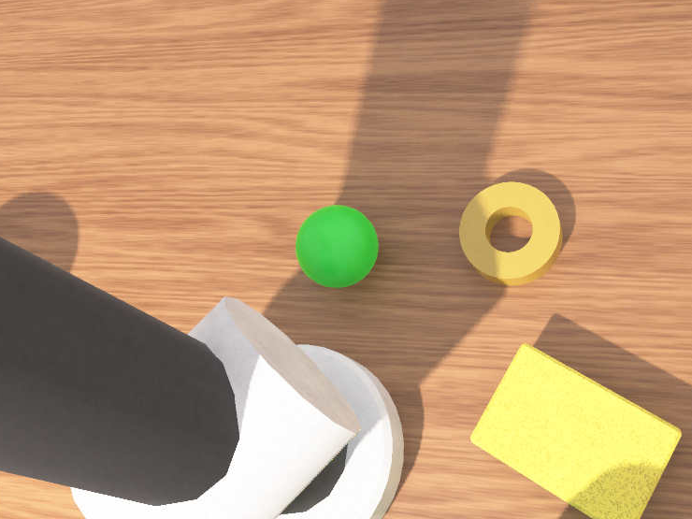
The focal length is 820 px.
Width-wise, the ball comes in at 54 millimeters.
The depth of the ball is 537 millimeters.
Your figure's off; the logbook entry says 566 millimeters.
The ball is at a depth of 566 millimeters.
